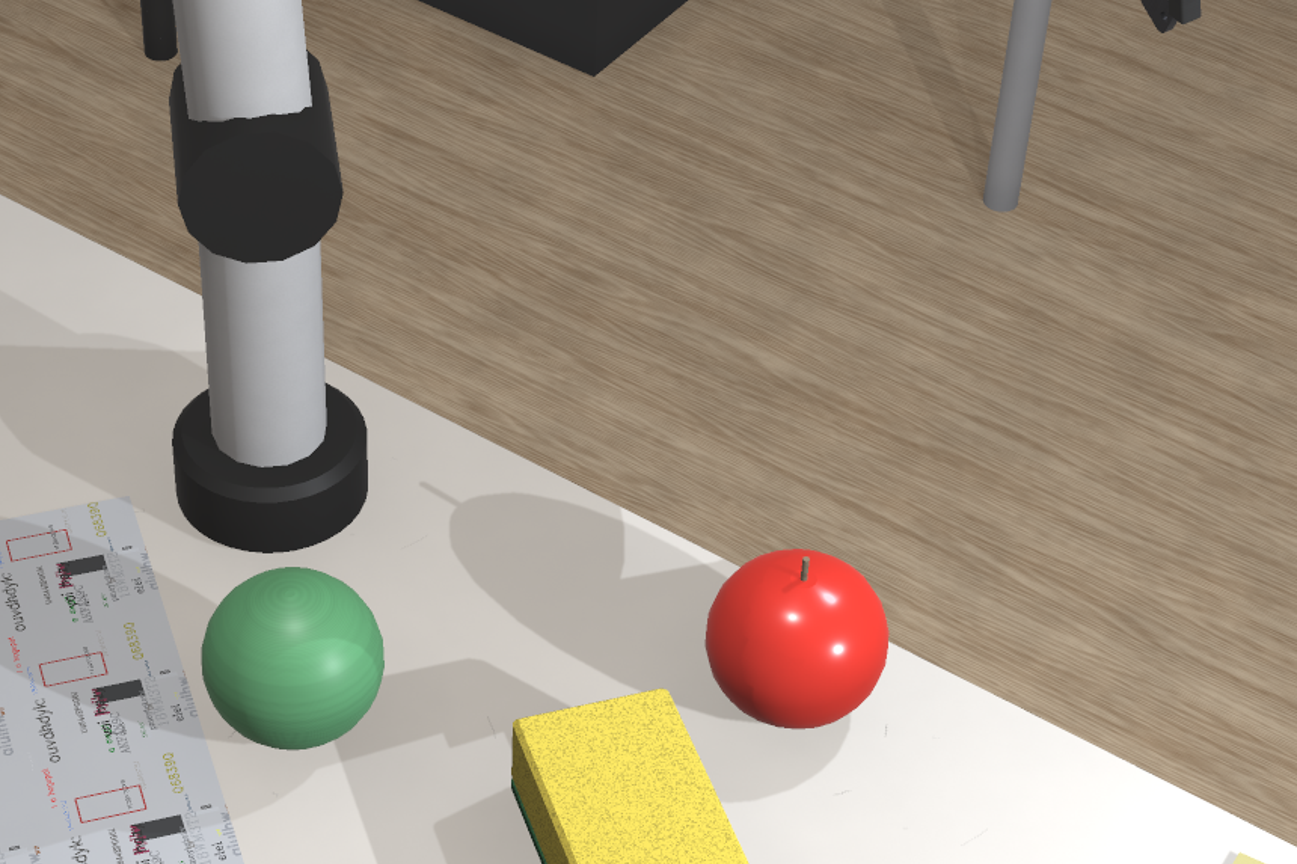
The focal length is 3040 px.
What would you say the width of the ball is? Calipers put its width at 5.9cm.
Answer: 5.9cm
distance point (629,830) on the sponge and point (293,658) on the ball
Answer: 12.2cm
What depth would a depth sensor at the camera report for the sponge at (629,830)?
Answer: That's 95.6cm.
